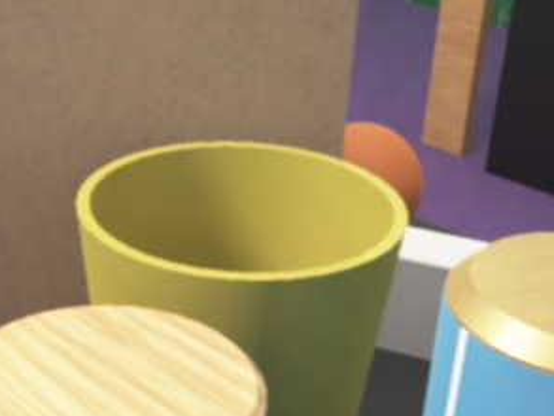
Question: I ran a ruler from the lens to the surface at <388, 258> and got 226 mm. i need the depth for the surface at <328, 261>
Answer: Depth: 269 mm.

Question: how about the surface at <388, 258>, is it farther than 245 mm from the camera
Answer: No

